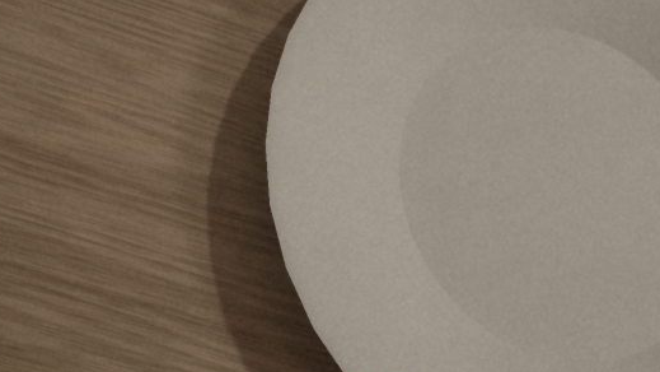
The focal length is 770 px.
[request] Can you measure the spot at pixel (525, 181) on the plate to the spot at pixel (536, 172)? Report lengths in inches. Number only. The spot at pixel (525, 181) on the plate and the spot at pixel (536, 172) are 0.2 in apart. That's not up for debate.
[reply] 0.2
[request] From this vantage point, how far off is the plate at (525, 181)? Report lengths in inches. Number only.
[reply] 9.8
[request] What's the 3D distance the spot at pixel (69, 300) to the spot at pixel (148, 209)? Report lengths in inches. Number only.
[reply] 1.3
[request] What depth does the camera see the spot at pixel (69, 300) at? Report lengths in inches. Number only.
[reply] 8.4
